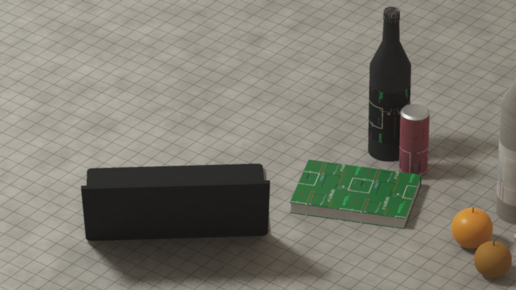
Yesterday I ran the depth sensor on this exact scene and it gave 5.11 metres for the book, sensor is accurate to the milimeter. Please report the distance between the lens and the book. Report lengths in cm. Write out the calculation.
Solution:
Distance ≈ 511.0 cm (given)
No estimate is needed, so the answer is 511.0 cm.
